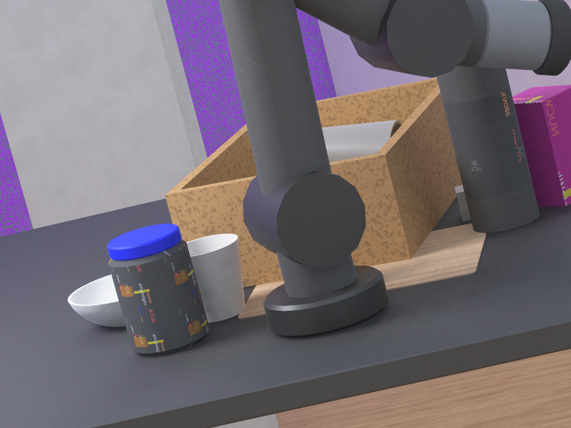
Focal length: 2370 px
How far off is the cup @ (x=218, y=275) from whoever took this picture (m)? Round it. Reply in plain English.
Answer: Depth: 2.5m.
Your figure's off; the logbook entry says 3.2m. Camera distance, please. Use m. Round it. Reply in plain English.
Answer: 3.2m from the camera.
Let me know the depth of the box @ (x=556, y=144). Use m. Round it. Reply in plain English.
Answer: Depth: 3.3m.
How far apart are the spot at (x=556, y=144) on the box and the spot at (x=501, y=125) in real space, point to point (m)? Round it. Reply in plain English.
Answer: 0.1m
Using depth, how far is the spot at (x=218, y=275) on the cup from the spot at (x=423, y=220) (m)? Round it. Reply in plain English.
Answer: I get 0.3m.
